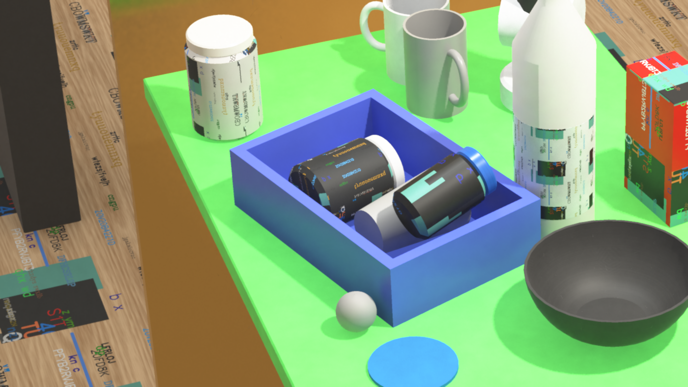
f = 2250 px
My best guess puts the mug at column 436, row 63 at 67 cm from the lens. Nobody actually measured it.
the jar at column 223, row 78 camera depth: 261 cm
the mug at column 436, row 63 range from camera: 264 cm
